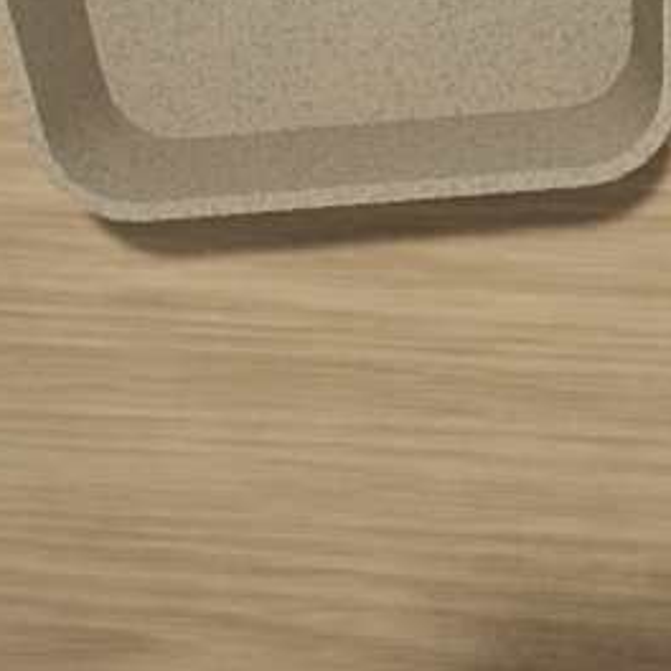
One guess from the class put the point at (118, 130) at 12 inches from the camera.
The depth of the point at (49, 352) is 18.5 inches.
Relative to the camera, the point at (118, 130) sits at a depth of 15.9 inches.
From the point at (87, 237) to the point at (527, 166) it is 7.4 inches.
